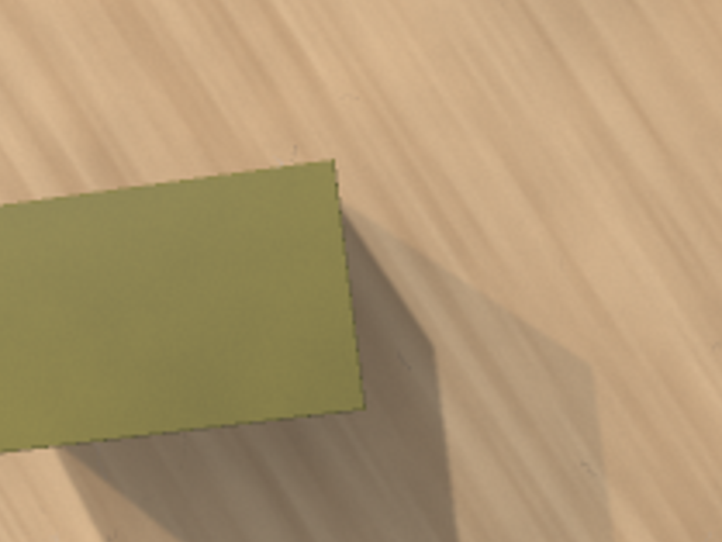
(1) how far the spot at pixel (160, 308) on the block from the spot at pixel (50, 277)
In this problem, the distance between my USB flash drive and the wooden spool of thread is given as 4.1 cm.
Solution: 2.1 cm.
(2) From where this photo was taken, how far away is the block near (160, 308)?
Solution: 18.8 cm.
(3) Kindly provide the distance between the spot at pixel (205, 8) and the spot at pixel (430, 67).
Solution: 5 cm.
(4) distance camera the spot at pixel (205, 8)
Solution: 23.7 cm.
